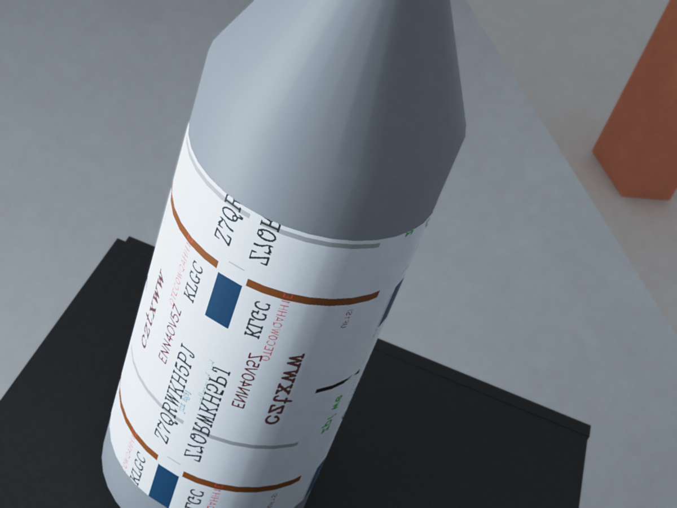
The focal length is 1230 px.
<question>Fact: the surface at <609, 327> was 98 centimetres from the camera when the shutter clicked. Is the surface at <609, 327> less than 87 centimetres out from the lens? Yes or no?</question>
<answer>No</answer>
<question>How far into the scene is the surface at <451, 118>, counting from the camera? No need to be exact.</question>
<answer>Approximately 27 centimetres</answer>
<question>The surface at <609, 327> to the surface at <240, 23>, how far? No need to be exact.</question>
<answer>Approximately 75 centimetres</answer>
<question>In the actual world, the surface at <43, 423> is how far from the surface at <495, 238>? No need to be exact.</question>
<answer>Approximately 70 centimetres</answer>
